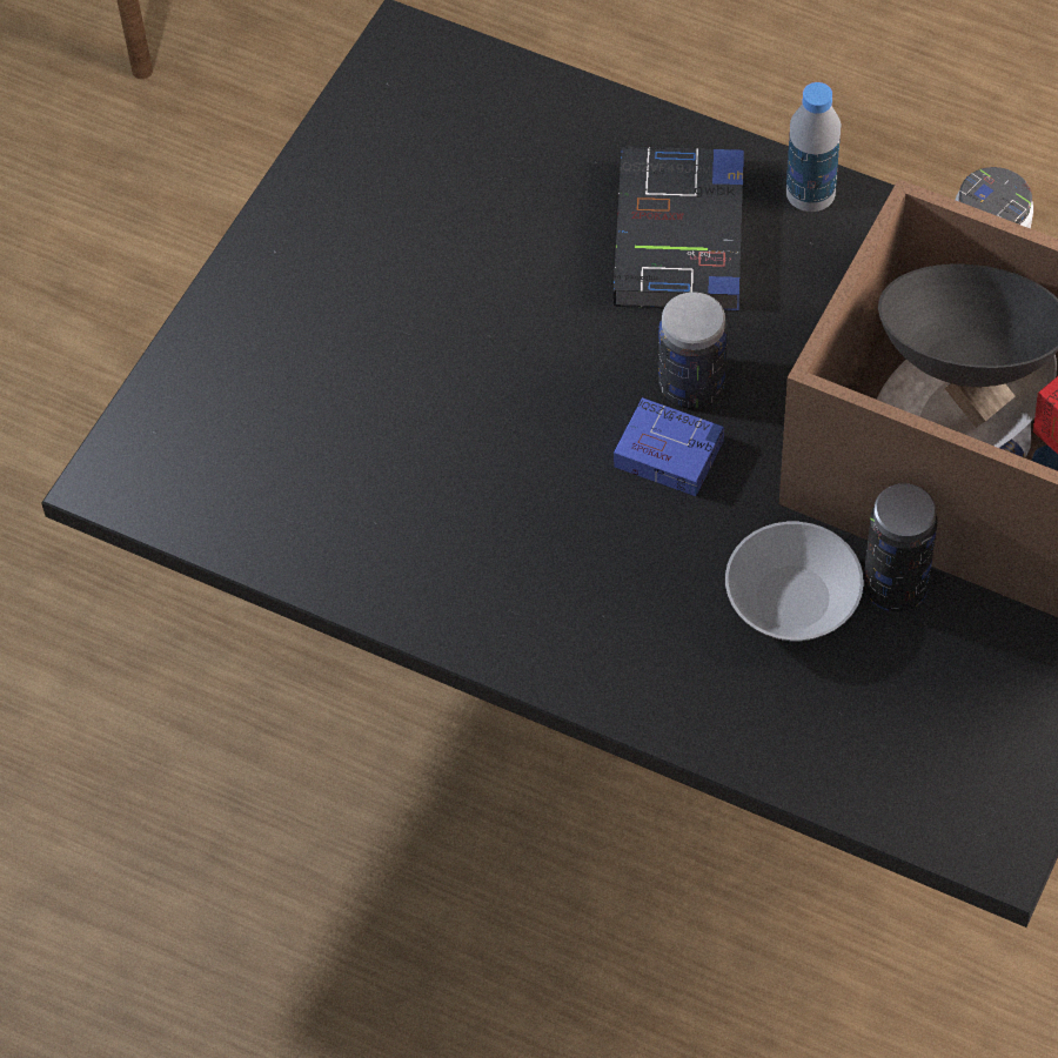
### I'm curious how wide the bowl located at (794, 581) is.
0.4 ft

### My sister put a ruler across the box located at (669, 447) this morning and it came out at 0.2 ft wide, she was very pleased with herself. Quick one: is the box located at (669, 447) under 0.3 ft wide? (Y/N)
Y

